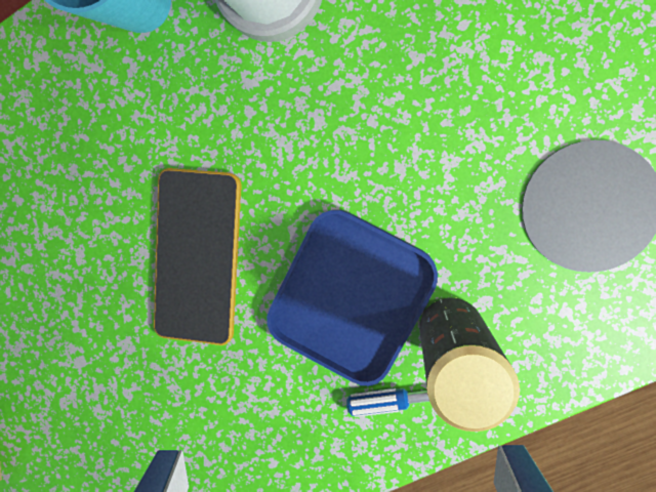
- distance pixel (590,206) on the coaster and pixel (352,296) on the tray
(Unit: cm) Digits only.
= 20.4
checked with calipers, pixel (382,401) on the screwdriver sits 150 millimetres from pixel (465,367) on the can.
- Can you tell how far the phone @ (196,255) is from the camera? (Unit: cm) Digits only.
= 44.1
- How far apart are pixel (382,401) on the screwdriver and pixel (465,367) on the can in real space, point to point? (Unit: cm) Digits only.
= 15
